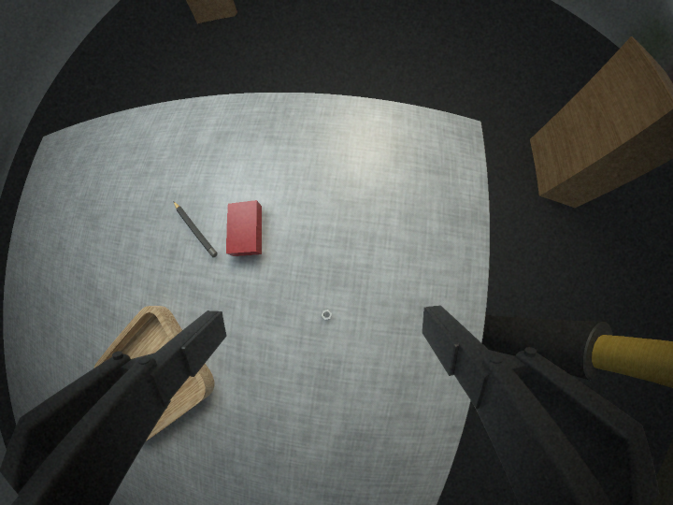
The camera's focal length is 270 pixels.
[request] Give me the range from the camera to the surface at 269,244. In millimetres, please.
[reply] 287 mm
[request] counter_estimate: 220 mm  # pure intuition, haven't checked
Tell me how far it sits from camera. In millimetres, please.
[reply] 287 mm
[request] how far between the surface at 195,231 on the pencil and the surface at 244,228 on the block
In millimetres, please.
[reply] 70 mm
